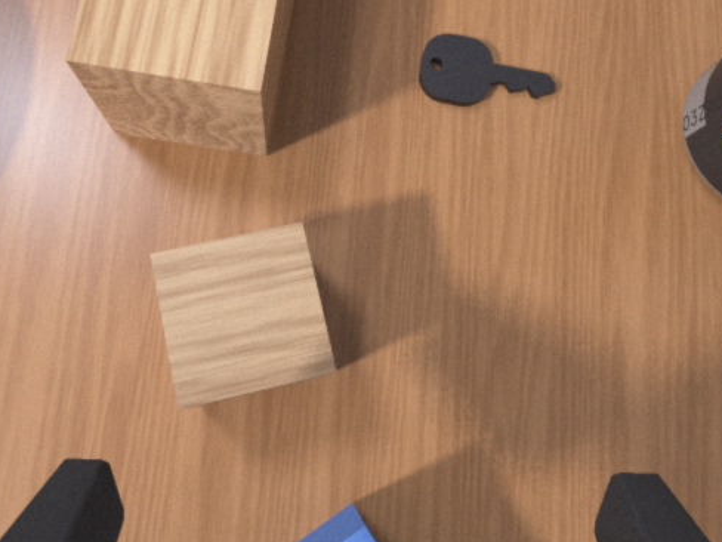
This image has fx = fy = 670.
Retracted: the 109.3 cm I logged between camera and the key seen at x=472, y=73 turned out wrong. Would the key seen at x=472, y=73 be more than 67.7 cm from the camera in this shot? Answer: no
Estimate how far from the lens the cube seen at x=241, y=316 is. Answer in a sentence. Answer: I'd estimate 15.3 cm.
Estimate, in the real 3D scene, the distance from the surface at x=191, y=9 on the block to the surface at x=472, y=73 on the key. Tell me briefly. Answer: Straight line: 9 cm.
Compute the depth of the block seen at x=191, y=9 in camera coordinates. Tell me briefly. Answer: 15.5 cm, roughly.
